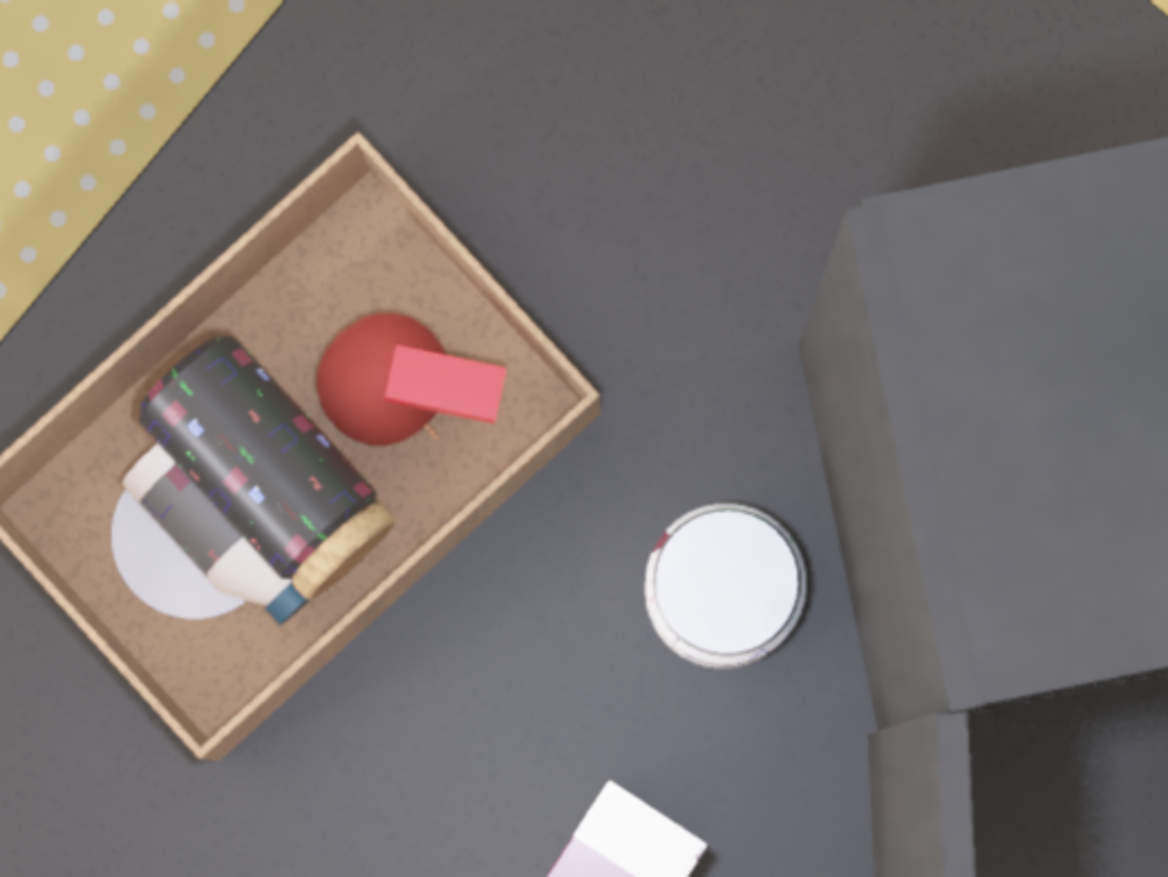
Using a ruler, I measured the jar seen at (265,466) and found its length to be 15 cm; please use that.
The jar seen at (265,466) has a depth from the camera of 253 cm.
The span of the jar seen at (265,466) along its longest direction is 15 cm.
